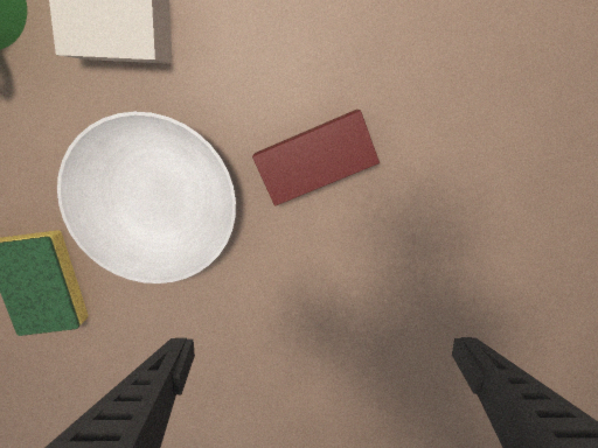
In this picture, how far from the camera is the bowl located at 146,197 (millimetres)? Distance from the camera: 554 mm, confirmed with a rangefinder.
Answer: 554
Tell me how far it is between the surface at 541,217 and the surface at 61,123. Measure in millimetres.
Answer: 651
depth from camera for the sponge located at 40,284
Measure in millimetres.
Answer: 560
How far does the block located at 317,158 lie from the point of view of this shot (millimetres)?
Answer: 508
